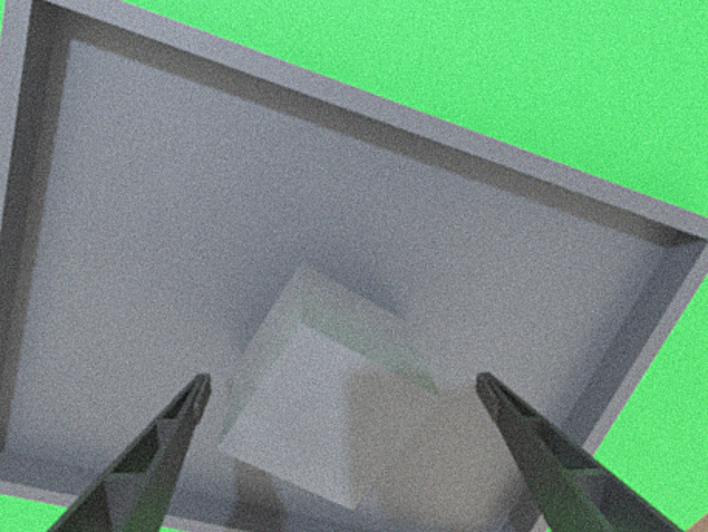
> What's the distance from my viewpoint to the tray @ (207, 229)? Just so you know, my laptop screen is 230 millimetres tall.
About 160 millimetres
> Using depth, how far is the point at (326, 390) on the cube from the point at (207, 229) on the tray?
About 76 millimetres
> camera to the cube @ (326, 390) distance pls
About 131 millimetres
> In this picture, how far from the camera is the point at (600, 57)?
About 159 millimetres
